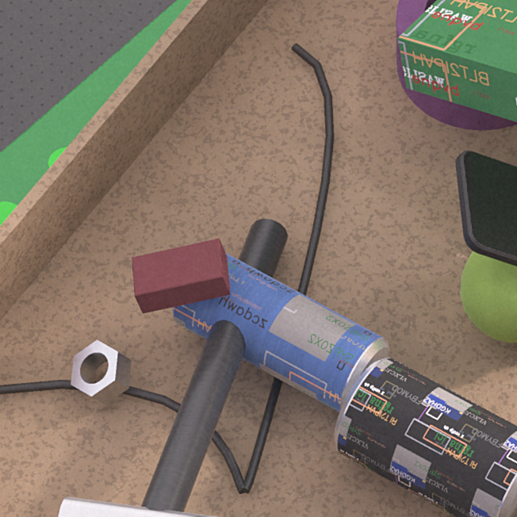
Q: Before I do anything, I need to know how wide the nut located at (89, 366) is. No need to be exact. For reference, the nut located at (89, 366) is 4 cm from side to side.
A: 4 cm
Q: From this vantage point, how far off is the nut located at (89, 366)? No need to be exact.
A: about 247 cm
